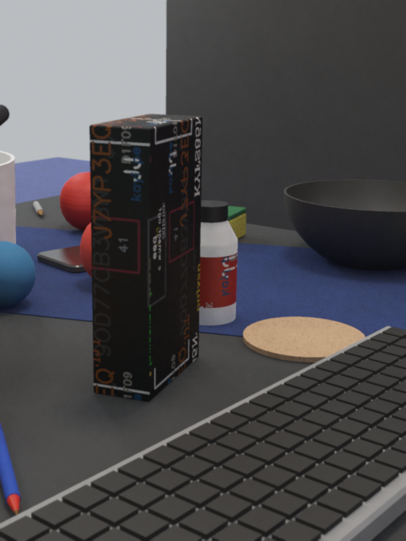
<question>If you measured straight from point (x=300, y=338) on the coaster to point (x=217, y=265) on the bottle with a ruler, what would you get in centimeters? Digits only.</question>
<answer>9</answer>
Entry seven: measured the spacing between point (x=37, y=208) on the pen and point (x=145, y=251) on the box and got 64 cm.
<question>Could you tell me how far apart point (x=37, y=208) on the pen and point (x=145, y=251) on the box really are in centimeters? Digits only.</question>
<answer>64</answer>
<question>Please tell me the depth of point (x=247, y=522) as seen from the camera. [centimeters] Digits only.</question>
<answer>40.5</answer>
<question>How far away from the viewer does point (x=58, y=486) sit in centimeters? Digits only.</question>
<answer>47.1</answer>
